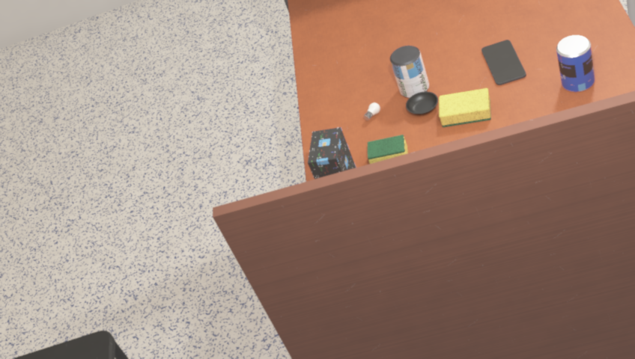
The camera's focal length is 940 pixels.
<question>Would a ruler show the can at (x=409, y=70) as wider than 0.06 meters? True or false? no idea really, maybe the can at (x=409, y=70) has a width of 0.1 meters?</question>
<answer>True.</answer>
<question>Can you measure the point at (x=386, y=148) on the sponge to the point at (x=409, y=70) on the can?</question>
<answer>Approximately 0.22 meters.</answer>
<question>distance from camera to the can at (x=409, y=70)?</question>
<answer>Approximately 2.22 meters.</answer>
